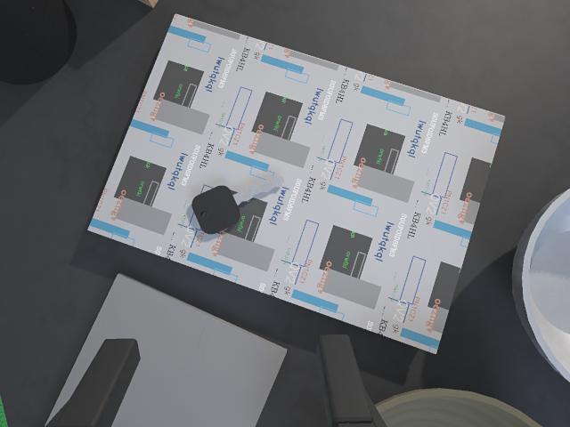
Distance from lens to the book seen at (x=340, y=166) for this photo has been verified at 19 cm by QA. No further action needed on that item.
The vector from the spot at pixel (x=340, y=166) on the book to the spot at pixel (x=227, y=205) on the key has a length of 6.4 cm.
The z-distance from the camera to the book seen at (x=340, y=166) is 19 cm.
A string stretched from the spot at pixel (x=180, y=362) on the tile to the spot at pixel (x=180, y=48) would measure 17.4 cm.
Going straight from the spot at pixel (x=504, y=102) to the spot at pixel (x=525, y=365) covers 14.7 cm.
